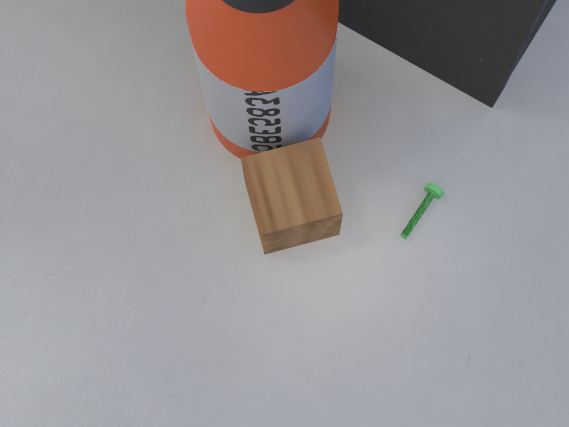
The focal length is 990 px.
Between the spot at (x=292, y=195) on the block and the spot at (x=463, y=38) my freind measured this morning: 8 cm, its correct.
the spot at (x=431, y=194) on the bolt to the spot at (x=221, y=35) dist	11 cm
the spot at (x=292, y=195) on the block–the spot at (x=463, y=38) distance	8 cm
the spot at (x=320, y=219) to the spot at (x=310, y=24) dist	8 cm
